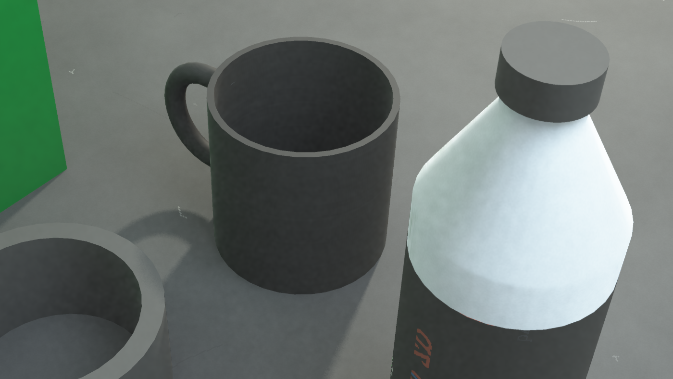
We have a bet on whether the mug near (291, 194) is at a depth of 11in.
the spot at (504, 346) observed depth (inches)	13
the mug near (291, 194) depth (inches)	18
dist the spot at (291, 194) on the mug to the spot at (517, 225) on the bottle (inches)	6
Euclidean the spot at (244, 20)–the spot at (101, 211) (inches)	7
